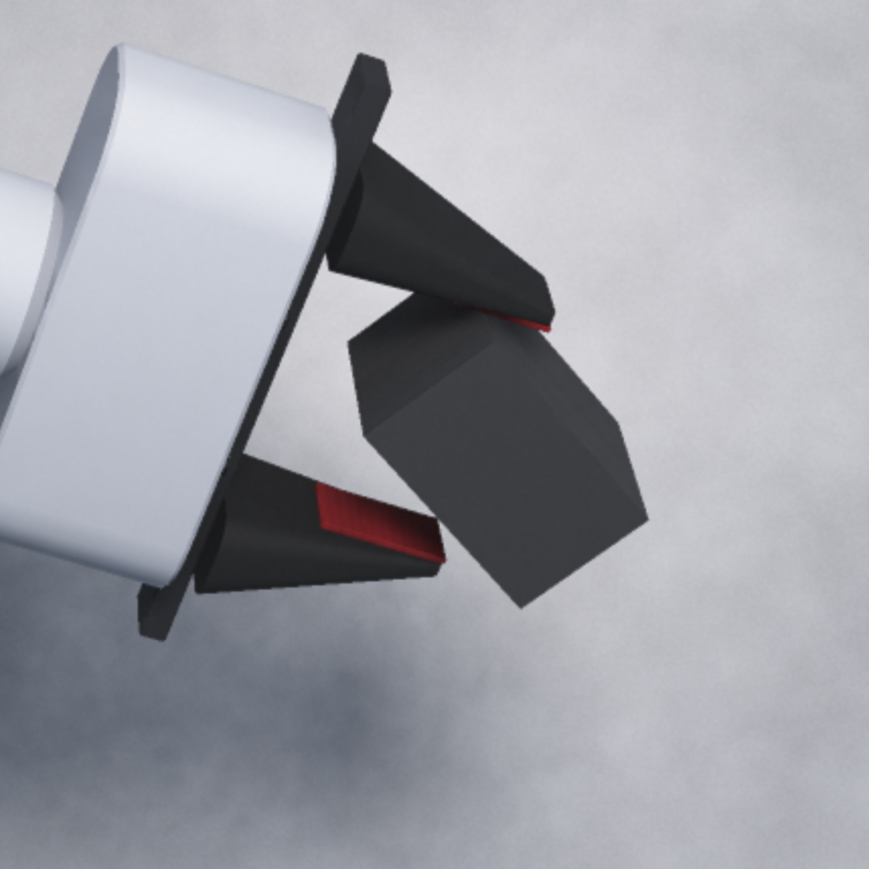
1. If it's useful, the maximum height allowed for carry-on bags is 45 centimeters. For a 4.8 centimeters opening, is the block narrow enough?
No
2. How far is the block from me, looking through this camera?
66.4 centimeters
